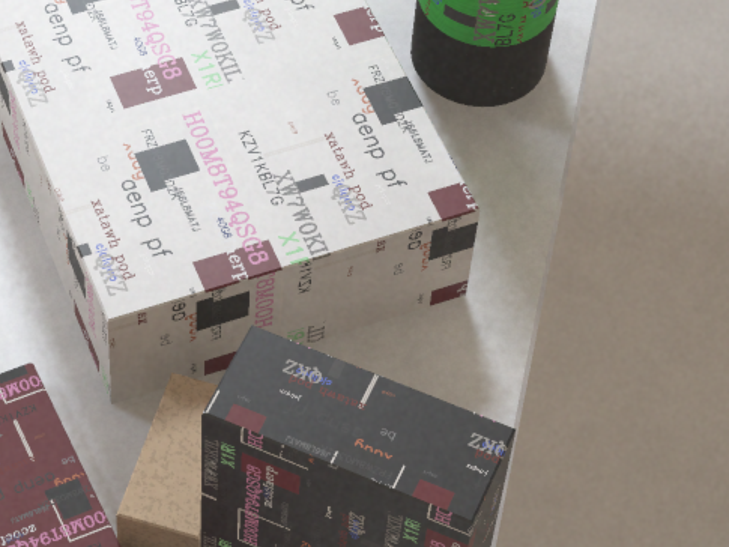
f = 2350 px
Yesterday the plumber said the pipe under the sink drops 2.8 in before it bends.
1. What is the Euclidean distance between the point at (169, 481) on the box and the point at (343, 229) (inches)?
4.7 in
